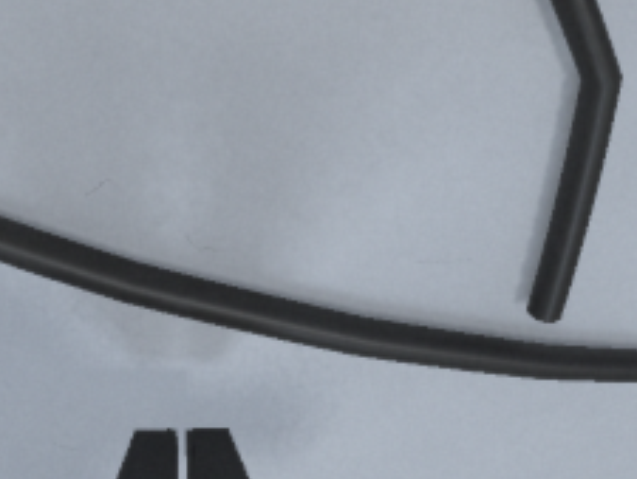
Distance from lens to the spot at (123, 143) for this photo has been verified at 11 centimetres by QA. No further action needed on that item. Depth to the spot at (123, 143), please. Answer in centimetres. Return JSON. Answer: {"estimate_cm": 11}
